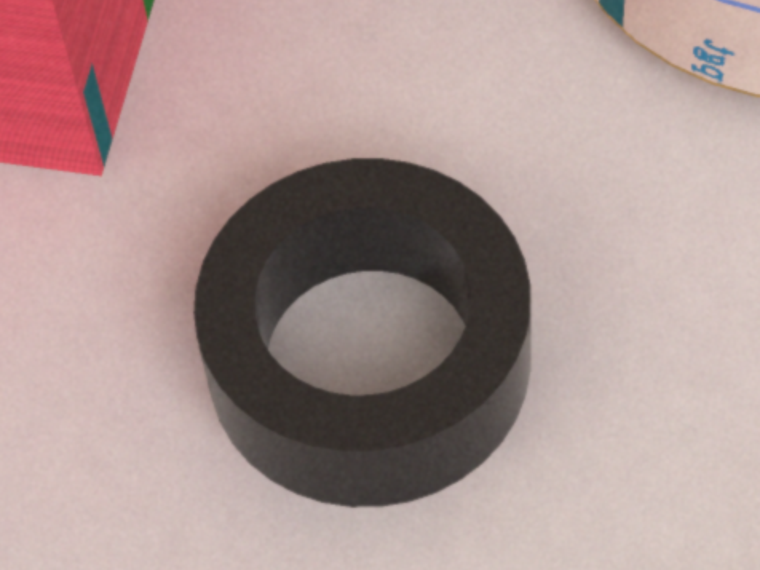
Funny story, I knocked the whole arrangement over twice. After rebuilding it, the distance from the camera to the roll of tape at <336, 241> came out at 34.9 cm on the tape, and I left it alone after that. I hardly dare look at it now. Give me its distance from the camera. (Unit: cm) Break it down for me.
Distance from the camera ≈ 34.9 cm (as stated)
Answer: 34.9 cm
